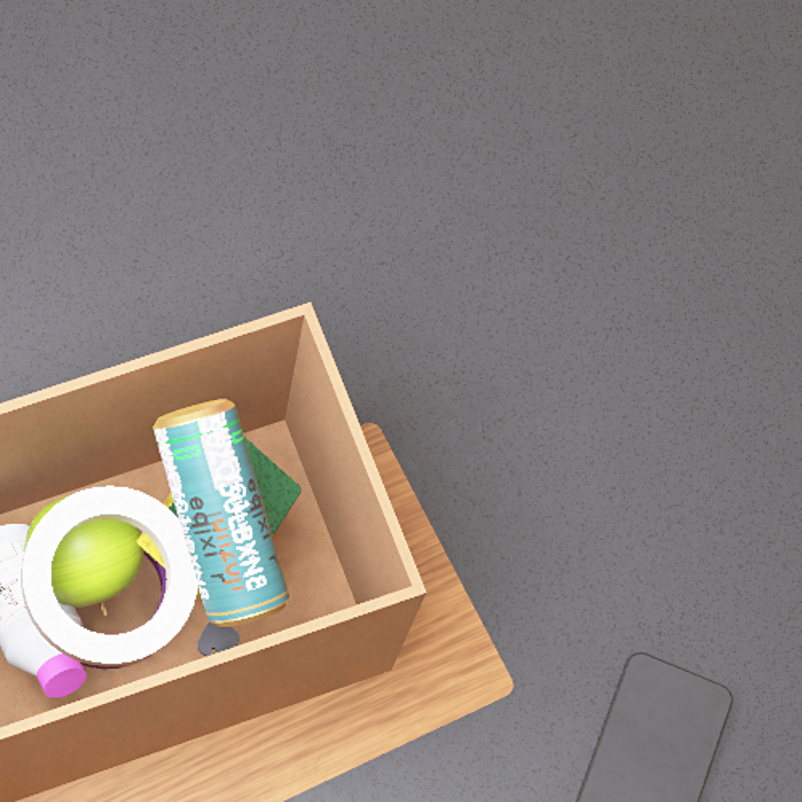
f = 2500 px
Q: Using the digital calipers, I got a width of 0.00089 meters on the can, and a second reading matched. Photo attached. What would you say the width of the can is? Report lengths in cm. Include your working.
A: 0.00089 meters can't be right, so I'll go by the picture.
Distance ~ 154.6 cm
Edge pixels: (182, 525), (262, 502)
Apparent size = sqrt((262 - 182)**2 + (525 - 502)**2) = 83 px
Physical size = distance * apparent size / focal length = 154.6 * 83 / 2500 = 5.1 cm
